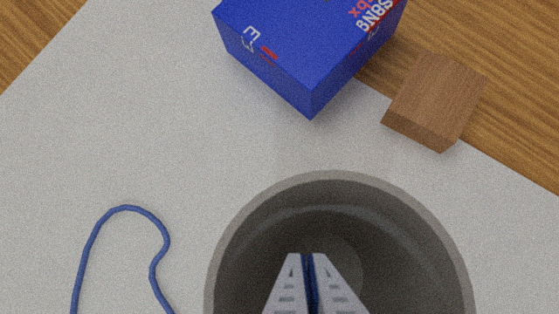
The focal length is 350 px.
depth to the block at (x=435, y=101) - 0.199 m
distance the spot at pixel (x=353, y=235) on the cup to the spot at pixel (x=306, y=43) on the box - 0.105 m
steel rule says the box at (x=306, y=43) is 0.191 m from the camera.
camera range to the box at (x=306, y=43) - 0.191 m
